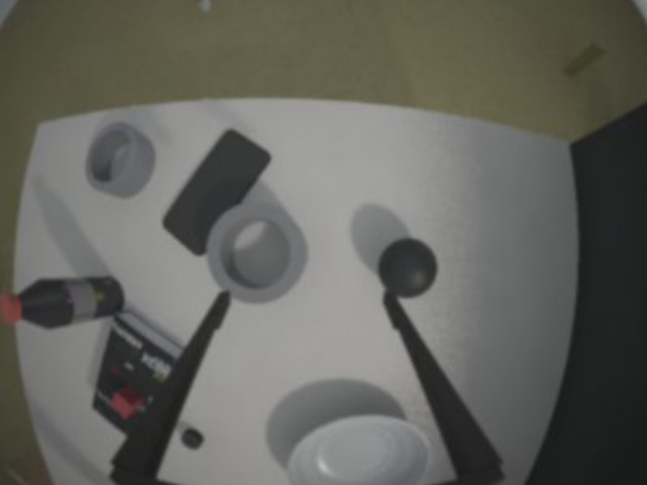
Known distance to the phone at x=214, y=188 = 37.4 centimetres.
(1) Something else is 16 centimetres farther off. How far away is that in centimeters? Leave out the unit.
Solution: 53.4
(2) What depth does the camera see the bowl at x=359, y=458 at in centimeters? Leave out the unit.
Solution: 35.8
